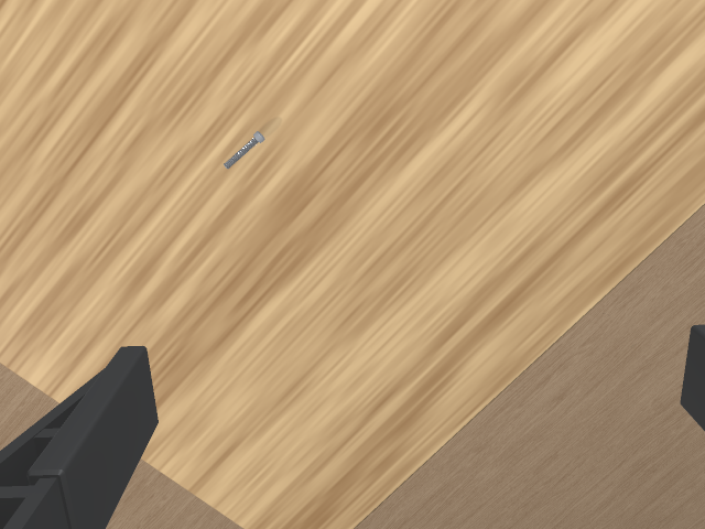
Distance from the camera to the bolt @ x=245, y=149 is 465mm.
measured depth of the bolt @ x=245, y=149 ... 465mm
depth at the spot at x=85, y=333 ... 514mm
